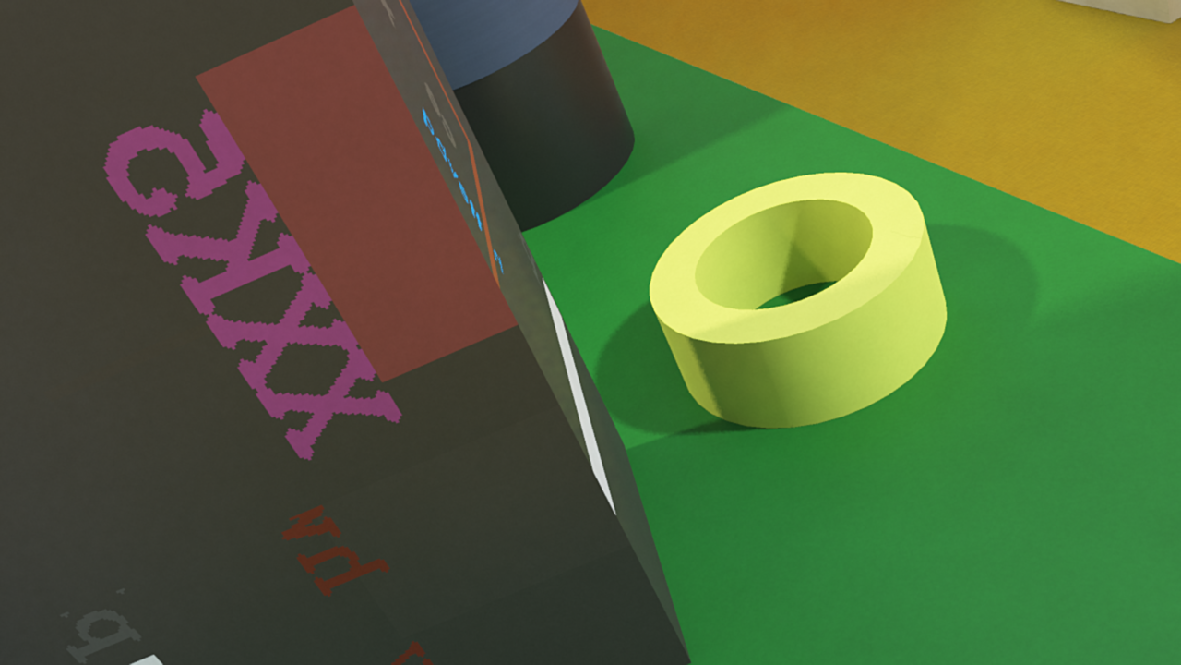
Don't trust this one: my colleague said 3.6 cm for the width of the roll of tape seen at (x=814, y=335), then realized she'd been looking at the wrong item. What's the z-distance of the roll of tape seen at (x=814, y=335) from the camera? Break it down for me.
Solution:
Physical size ≈ 4.7 cm
Endpoints: (672, 353), (931, 249)
Size in the image = √((931 - 672)² + (353 - 249)²) = 279 px
Focal length ≈ 1200 px
Depth = focal length × physical size / size in the image = 1200 × 4.7 / 279 = 20.2 cm
